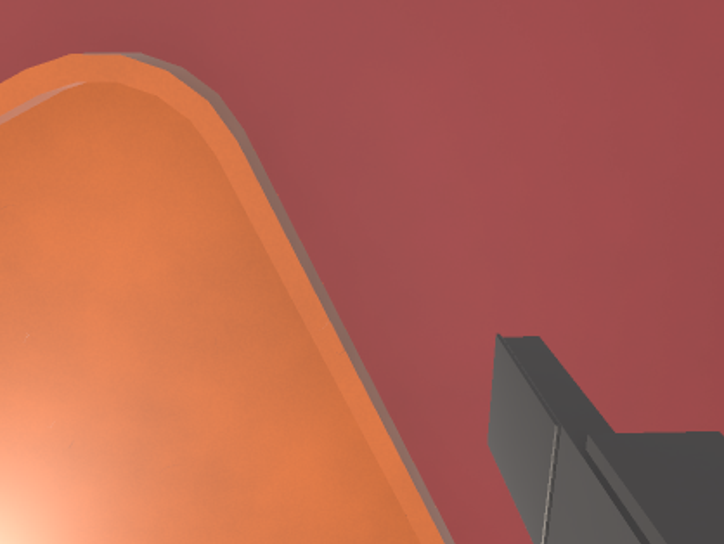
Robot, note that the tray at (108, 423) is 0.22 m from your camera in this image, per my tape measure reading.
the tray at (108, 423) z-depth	0.22 m
